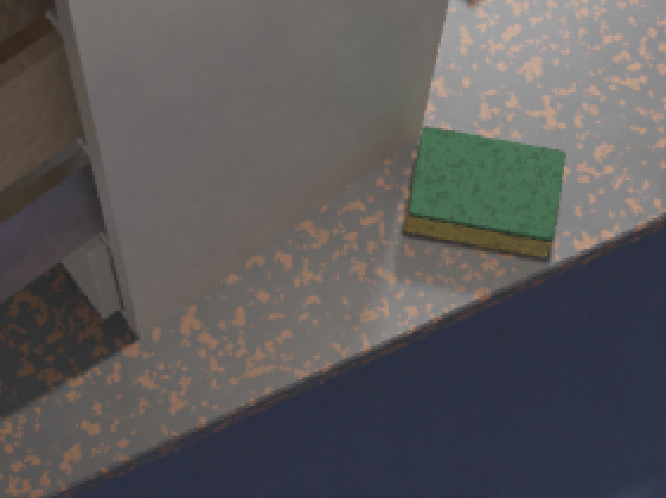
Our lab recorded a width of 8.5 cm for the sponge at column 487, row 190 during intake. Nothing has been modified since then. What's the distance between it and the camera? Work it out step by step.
True span ~ 8.5 cm (from the question)
Edge pixels: (412, 178), (557, 204)
Span in the image = sqrt((557 - 412)**2 + (204 - 178)**2) = 147 px
Focal length ~ 2040 px
Distance = focal length * true span / span in the image = 2040 * 8.5 / 147 = 118.0 cm
